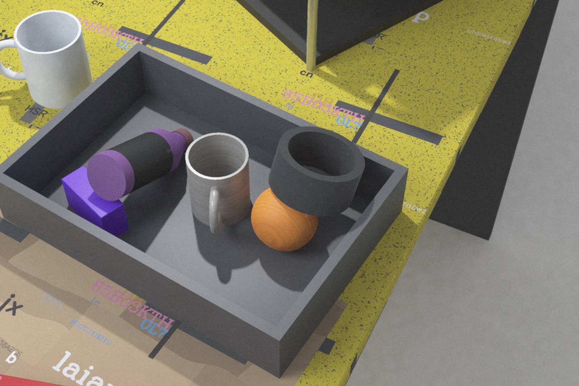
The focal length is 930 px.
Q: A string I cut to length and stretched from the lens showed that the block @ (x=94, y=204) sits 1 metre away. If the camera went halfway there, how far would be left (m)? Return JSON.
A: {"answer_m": 0.5}
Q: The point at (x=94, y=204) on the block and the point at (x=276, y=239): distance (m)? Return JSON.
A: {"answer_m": 0.201}
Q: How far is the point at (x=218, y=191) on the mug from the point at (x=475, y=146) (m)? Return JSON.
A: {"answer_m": 1.013}
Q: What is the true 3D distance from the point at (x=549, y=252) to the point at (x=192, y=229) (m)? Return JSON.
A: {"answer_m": 1.228}
